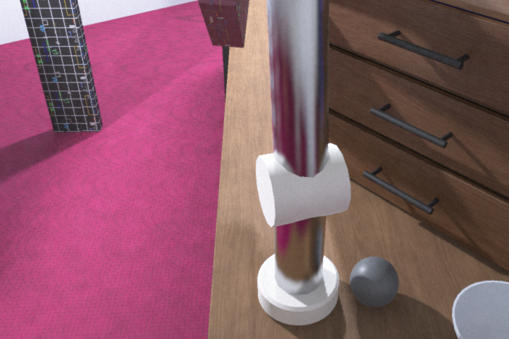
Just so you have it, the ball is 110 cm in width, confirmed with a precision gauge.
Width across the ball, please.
It looks closer to 6.4 cm, so I'd double-check that 110 cm.
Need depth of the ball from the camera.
about 69.5 cm
